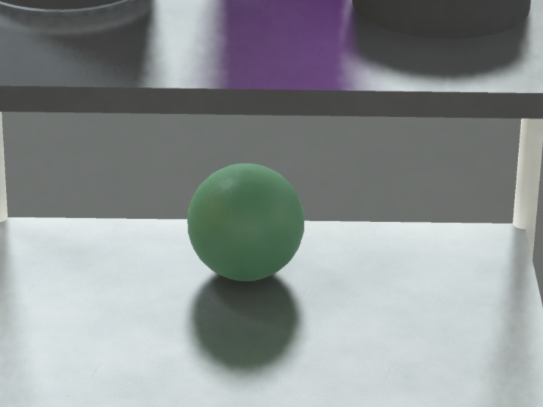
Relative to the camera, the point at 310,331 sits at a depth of 93cm.
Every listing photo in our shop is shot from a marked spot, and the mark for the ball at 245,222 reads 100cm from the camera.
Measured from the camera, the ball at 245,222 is 100cm away.
